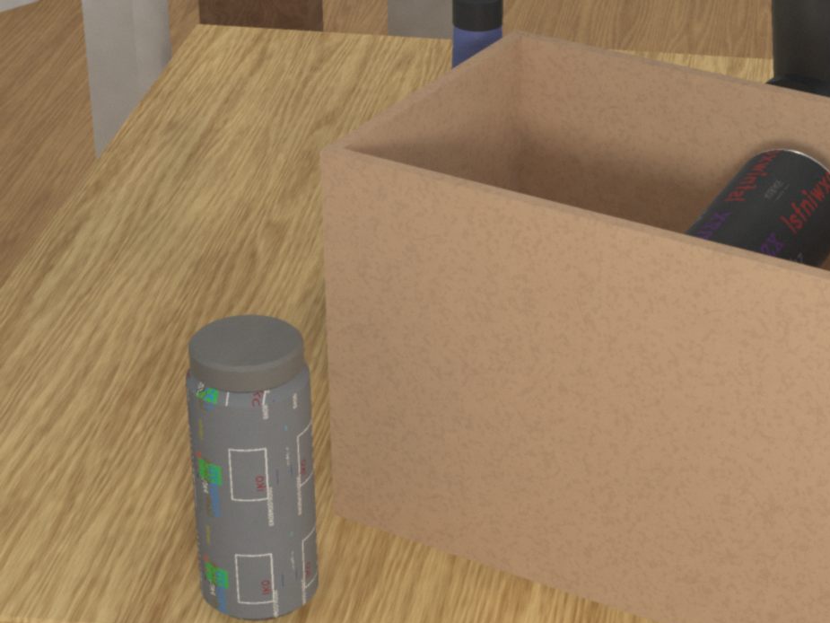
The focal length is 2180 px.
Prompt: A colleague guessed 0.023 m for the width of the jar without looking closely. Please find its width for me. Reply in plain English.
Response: The physical width of the jar comes out to 0.06 m.

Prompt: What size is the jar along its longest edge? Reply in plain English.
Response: The overall length of the jar works out to 0.158 m.

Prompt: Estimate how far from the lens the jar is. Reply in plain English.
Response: The distance between the lens and the jar is 1.067 m.

